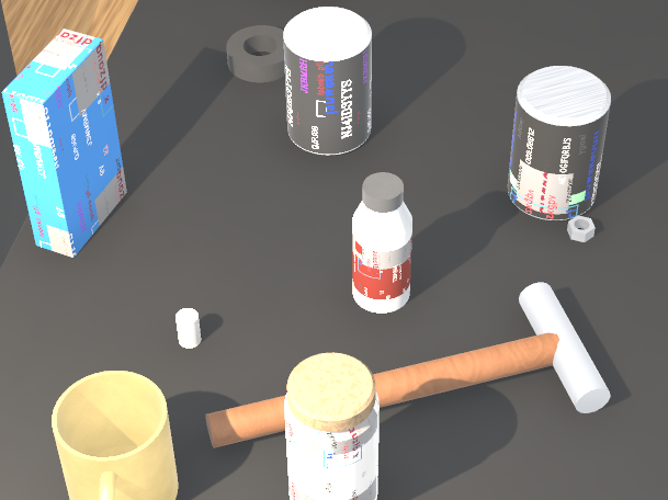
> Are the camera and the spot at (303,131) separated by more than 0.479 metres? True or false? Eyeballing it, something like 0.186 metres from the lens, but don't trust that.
true
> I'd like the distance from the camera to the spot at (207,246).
approx. 1.163 metres
